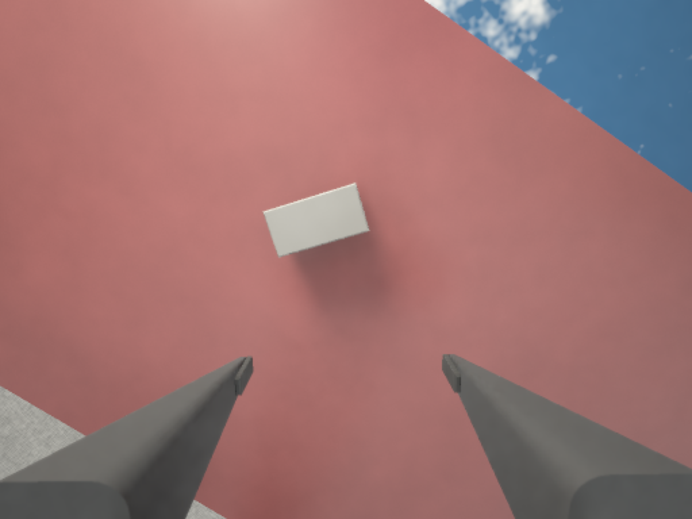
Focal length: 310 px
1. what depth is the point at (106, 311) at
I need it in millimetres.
204 mm
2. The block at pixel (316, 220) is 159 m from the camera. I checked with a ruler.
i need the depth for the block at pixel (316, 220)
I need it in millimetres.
It looks closer to 159 mm, so I'd double-check that 159 m.
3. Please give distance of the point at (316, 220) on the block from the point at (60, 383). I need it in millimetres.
221 mm
